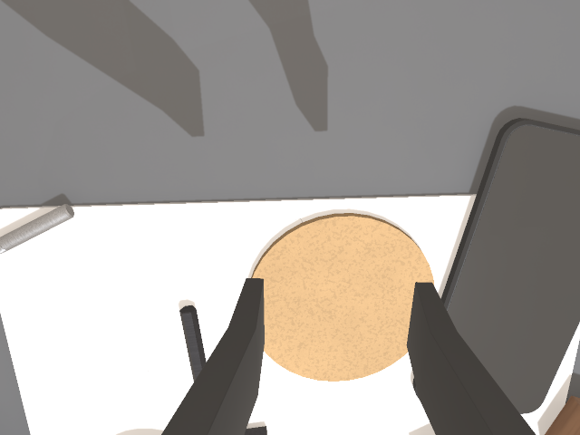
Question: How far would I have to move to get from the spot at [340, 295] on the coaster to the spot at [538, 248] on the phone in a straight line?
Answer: About 9.5 cm

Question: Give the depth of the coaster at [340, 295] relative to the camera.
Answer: About 24.9 cm

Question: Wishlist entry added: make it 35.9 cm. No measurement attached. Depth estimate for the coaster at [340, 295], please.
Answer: About 24.9 cm

